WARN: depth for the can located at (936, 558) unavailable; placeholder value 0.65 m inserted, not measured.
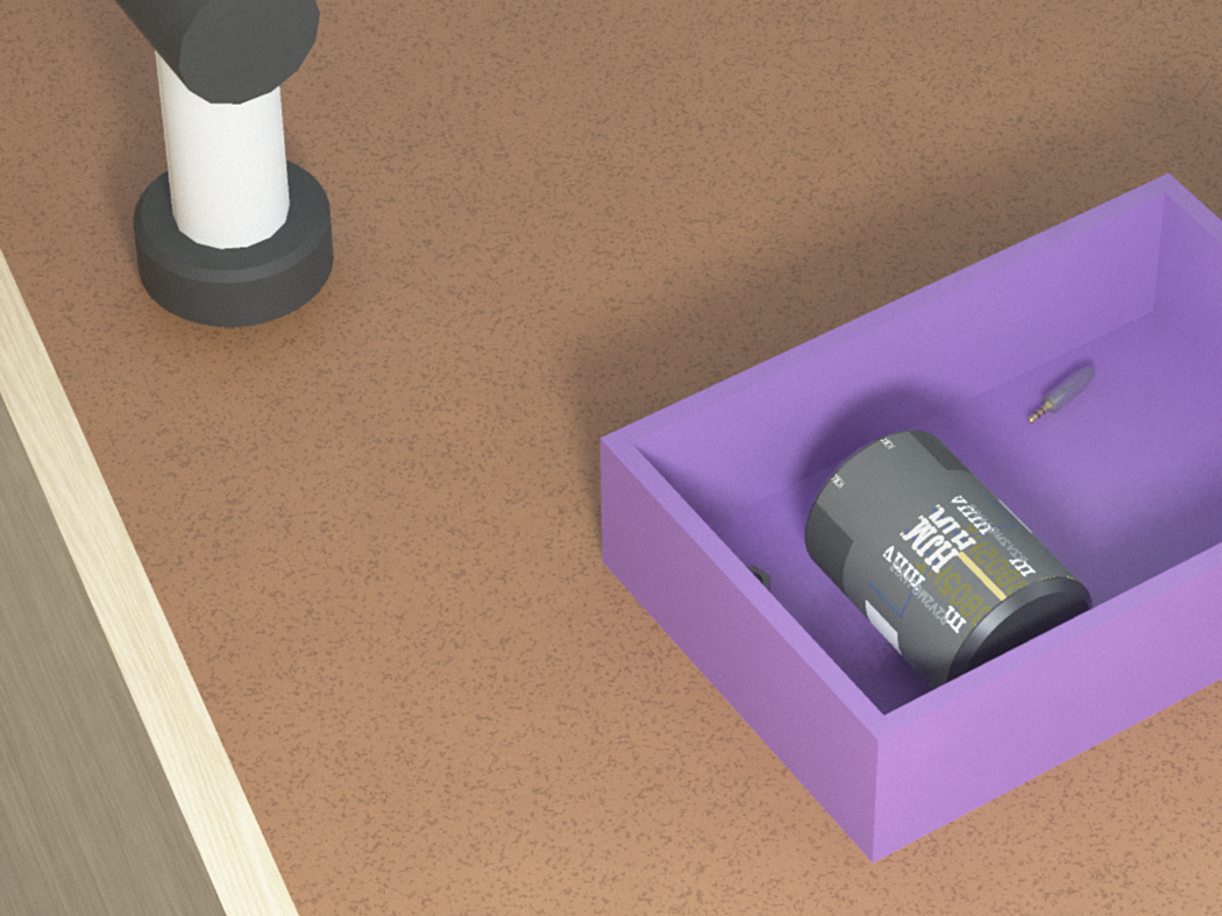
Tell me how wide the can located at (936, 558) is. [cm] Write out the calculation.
Distance ≈ 184.7 cm
Edges: (873, 623), (1001, 503)
Span in pixels = sqrt((1001 - 873)^2 + (623 - 503)^2) = 175 px
Focal length ≈ 4490 px
Physical span = distance * span in pixels / focal length = 184.7 * 175 / 4490 = 7.2 cm
